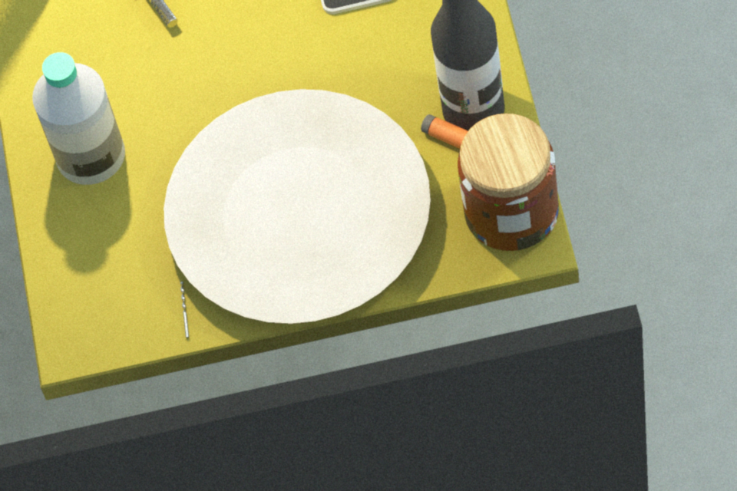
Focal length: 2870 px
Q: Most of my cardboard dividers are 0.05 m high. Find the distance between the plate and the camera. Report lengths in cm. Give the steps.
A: True size: about 25.0 cm
Edge pixels: (164, 206), (429, 206)
Apparent size = 429 - 164 = 265 px
Depth = focal length * true size / apparent size = 2870 * 25.0 / 265 = 270.8 cm
